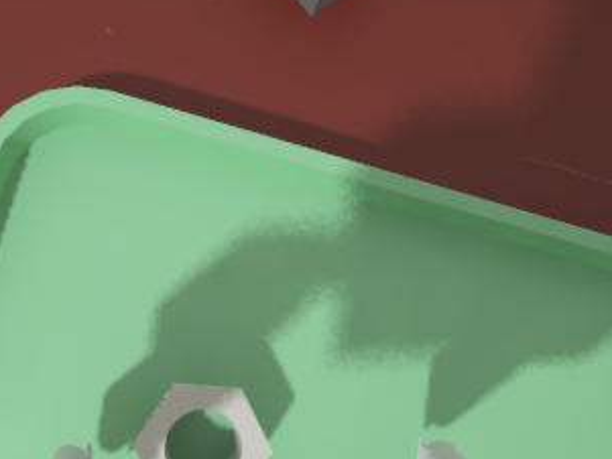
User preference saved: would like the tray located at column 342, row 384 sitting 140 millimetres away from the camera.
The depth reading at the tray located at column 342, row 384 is 165 millimetres.
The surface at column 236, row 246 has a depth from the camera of 168 millimetres.
